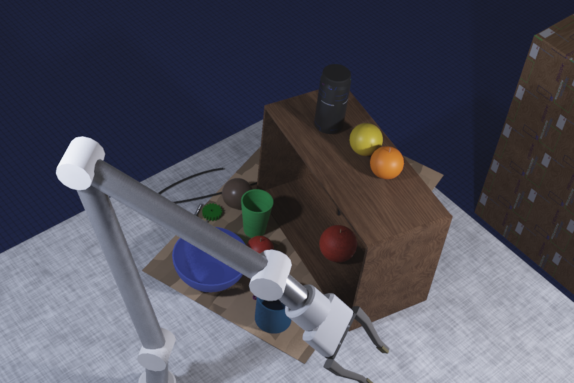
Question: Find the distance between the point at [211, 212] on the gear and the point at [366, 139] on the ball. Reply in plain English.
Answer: It comes to 44 cm.

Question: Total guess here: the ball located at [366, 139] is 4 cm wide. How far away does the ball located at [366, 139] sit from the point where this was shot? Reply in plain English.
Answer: 198 cm, roughly.

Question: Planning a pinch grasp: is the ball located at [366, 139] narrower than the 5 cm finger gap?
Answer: no

